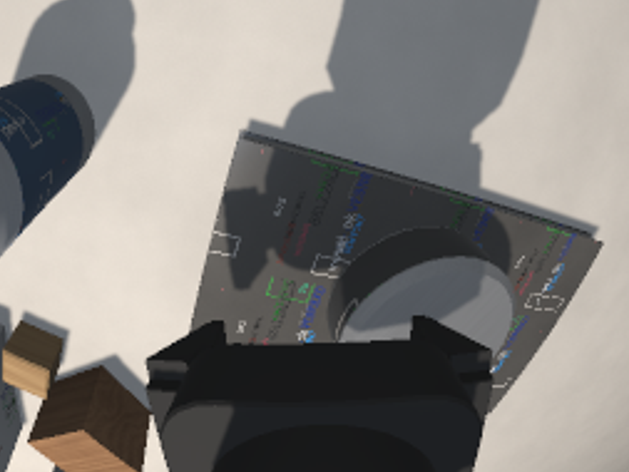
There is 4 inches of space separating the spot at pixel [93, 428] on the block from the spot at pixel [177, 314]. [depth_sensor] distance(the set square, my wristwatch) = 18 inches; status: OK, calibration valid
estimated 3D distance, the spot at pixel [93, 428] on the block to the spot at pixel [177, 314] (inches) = 4
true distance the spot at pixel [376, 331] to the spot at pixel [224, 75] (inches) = 6
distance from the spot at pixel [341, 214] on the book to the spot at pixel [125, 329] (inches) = 7
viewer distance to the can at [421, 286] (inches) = 8
